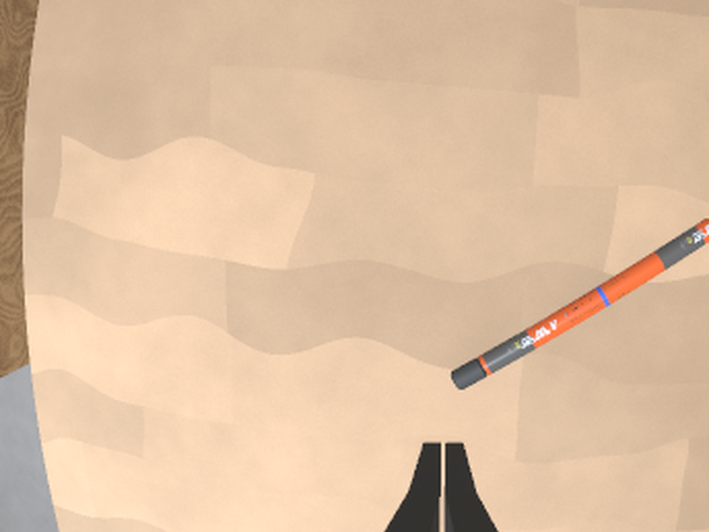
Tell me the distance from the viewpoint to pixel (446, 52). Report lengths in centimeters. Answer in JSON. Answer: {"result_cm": 20.1}
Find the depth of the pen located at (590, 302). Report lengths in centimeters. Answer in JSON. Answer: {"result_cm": 19.9}
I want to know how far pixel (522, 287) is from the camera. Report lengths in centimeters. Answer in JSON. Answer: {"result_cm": 21.1}
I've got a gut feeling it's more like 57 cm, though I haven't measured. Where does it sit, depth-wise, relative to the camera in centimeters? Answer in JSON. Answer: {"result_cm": 21.1}
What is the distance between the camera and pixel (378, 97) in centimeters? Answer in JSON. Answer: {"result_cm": 20.9}
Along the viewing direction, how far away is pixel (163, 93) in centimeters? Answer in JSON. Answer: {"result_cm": 22.3}
